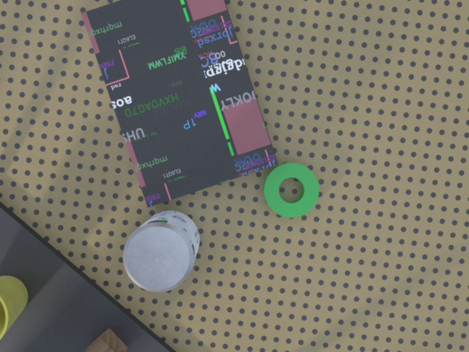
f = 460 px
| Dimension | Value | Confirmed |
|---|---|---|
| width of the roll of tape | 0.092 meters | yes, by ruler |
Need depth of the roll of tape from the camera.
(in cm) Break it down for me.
Real span ≈ 9.2 cm, as given
Edges: (263, 190), (318, 190)
Span in pixels = 318 - 263 = 55 px
Depth = focal length · real span / span in pixels = 460 · 9.2 / 55 = 76.9 cm
